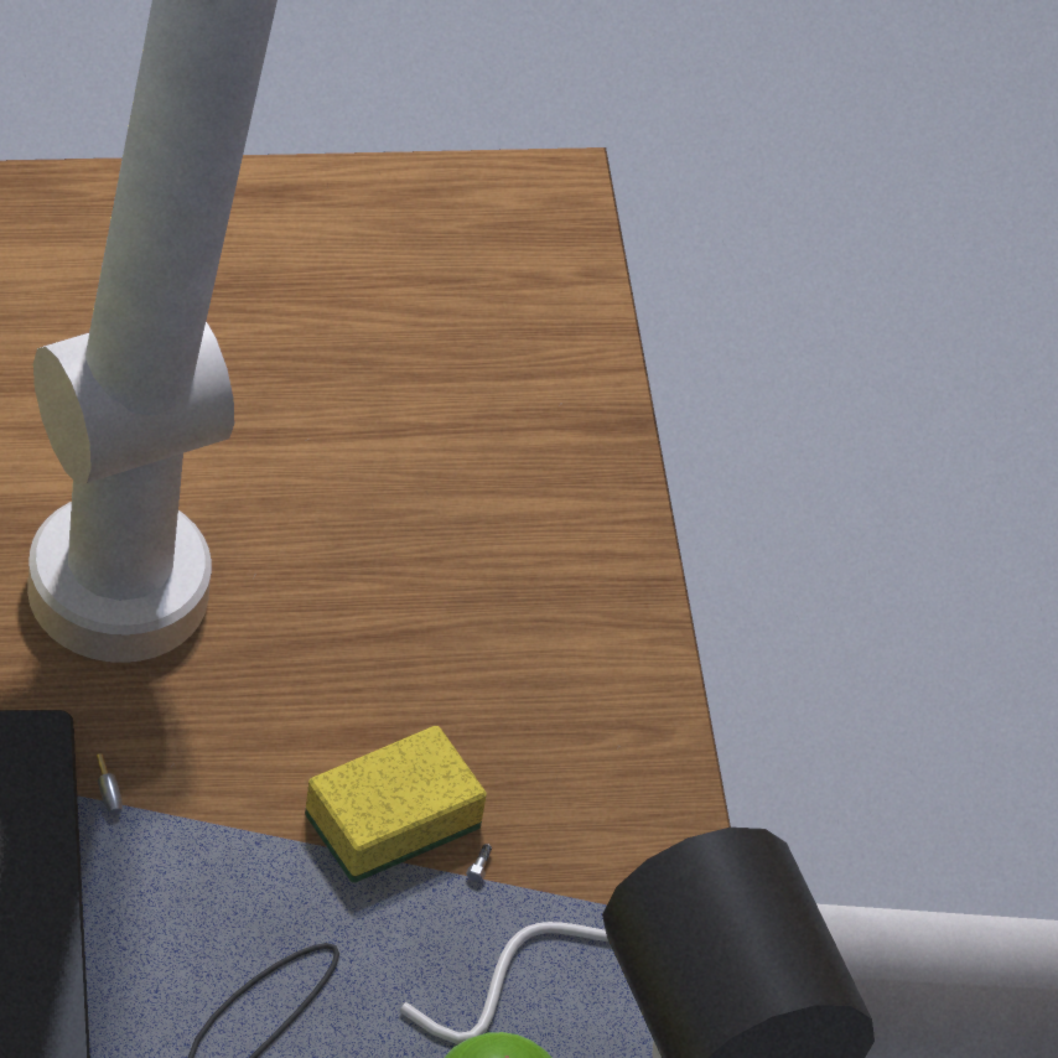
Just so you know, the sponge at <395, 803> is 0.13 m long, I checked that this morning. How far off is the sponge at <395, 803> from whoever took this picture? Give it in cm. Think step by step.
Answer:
True size ≈ 13.0 cm (from the question)
Edge pixels: (320, 836), (470, 770)
Size in pixels = sqrt((470 - 320)^2 + (836 - 770)^2) = 164 px
Focal length ≈ 5380 px
Distance from the camera = focal length * true size / size in pixels = 5380 * 13.0 / 164 = 426.5 cm
